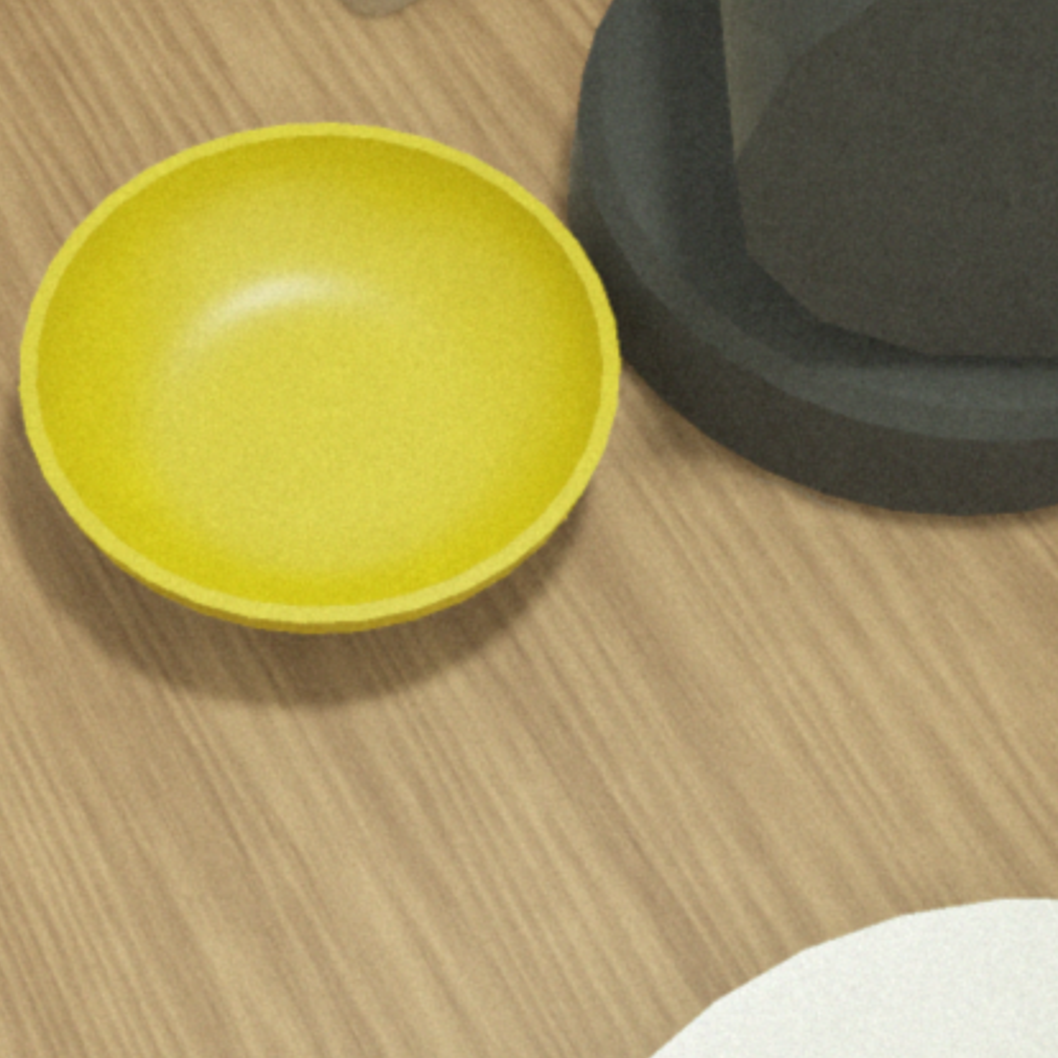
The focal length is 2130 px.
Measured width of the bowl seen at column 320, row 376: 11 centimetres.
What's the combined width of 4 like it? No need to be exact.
It works out to 44 centimetres.
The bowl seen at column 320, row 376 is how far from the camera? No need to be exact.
That's 42 centimetres.
